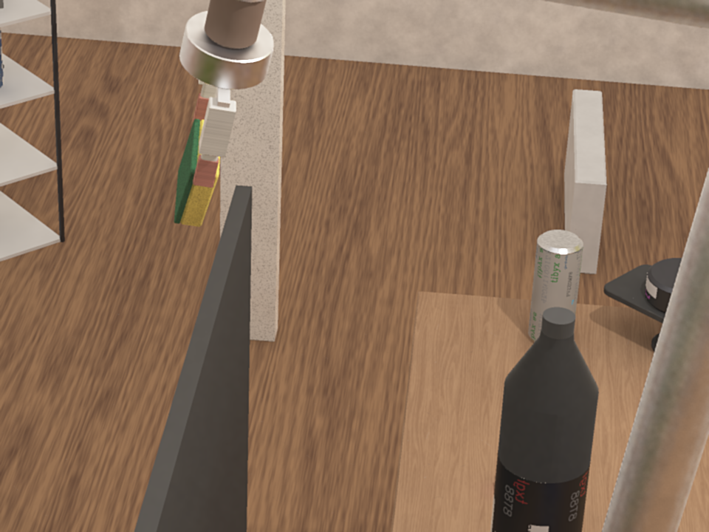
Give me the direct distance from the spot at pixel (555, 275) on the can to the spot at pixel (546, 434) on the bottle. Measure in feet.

Approximately 1.6 feet.

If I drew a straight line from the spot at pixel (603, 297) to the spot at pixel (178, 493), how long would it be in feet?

approx 6.5 feet

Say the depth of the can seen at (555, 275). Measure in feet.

The can seen at (555, 275) sits about 7.5 feet away.

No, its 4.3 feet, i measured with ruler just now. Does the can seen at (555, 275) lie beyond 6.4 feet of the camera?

no

